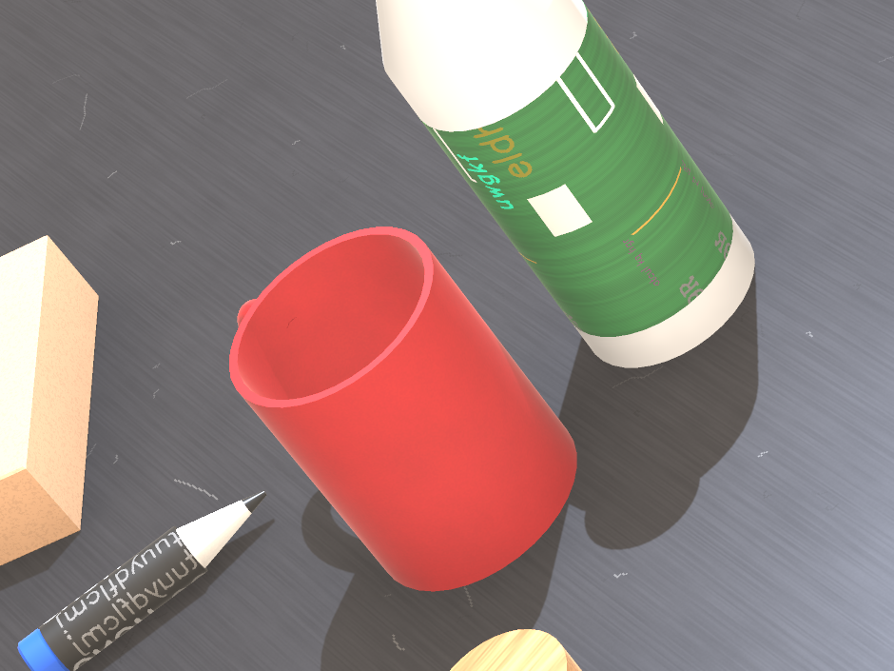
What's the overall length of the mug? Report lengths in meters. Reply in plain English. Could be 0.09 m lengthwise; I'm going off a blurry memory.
It measures roughly 0.11 m.
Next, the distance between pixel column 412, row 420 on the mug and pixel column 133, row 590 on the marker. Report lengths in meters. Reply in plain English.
It's about 0.15 m.
